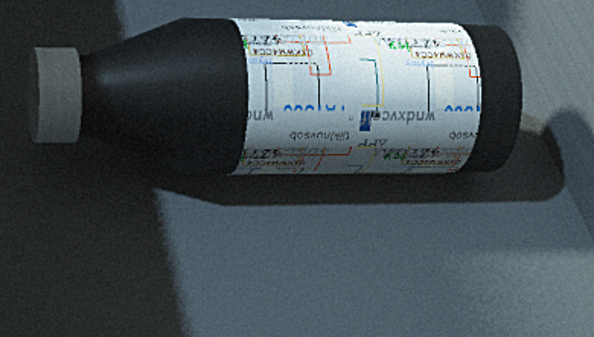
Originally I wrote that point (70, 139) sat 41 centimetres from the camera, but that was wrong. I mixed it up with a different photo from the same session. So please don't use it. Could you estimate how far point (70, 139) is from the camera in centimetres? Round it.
Roughly 44 centimetres.
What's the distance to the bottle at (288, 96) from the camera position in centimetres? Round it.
44 centimetres, roughly.
